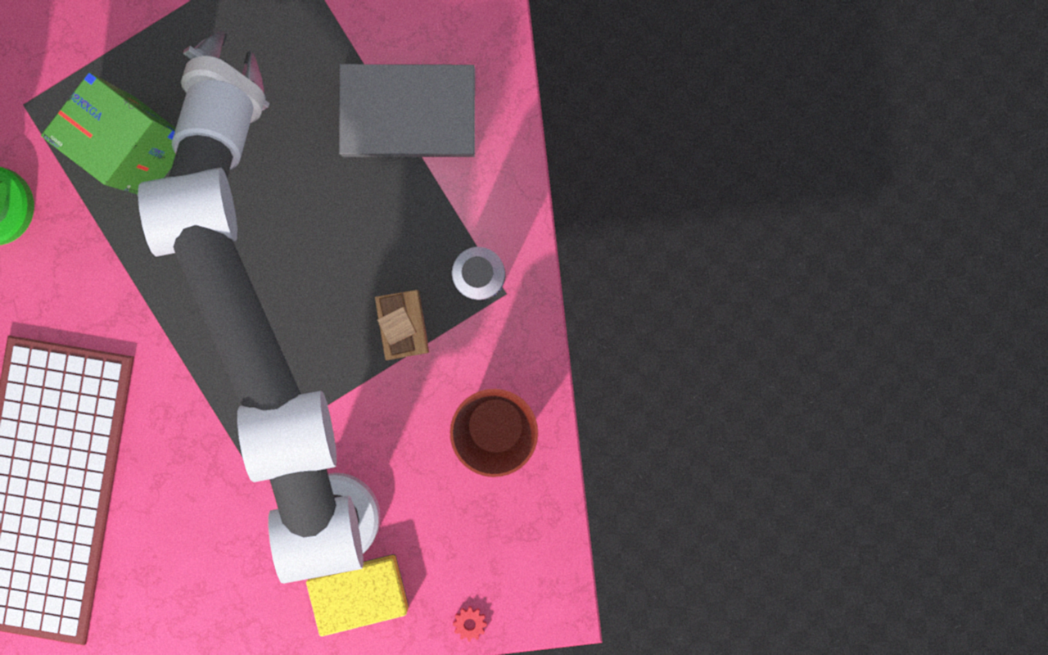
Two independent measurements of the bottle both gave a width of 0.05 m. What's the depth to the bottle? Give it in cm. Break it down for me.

True size ~ 5.0 cm (as stated)
Edges: (453, 273), (505, 273)
Apparent size = 505 - 453 = 52 px
Focal length ~ 1800 px
Depth = focal length * true size / apparent size = 1800 * 5.0 / 52 = 173.1 cm
